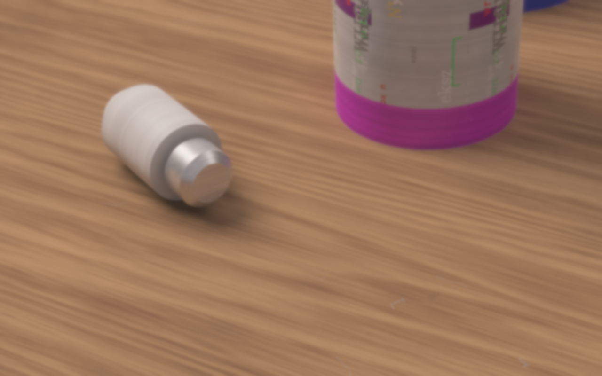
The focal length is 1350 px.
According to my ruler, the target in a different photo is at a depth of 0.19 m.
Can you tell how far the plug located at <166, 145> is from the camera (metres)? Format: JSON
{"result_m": 0.39}
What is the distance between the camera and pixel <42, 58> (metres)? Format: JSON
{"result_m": 0.483}
